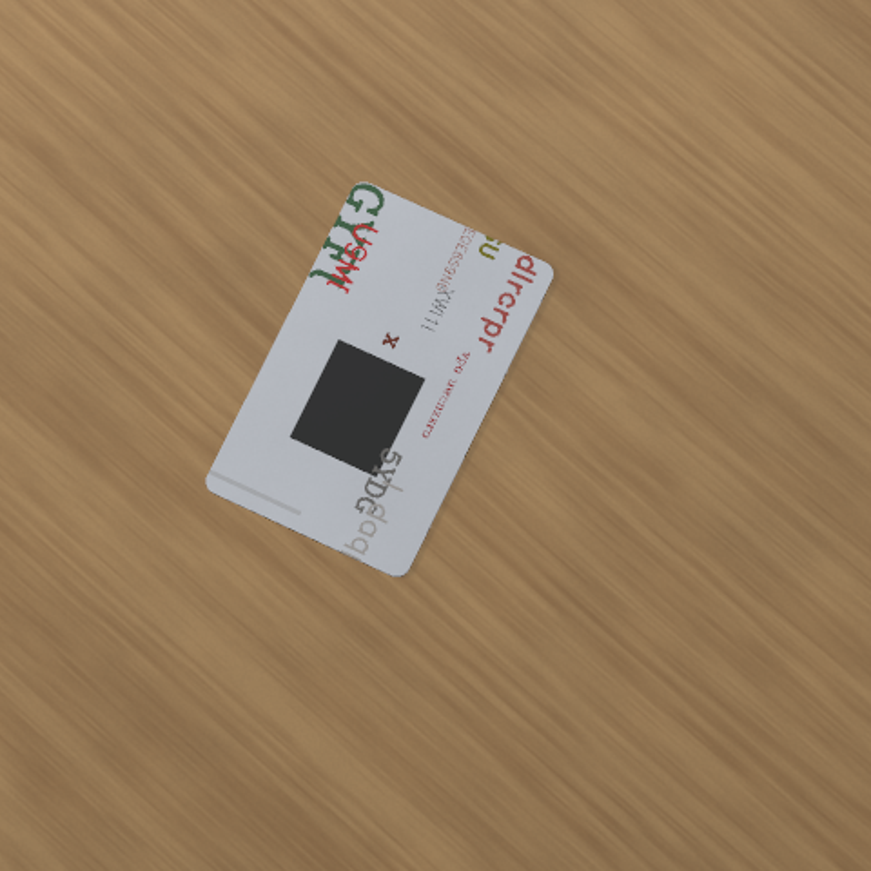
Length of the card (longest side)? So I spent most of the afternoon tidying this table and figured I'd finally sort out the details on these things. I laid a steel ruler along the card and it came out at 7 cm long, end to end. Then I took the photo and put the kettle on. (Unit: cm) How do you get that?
Actual span = 7.0 cm (from the question)
So the length is 7.0 cm.
